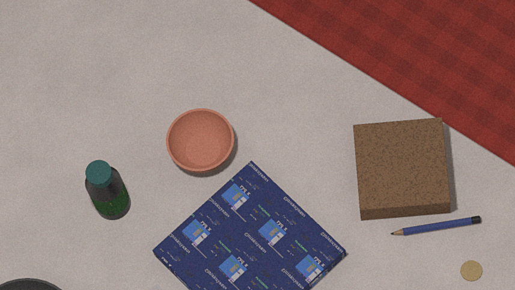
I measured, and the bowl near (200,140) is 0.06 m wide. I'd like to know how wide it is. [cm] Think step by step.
True span = 6.0 cm (from the question)
So the width is 6.0 cm.
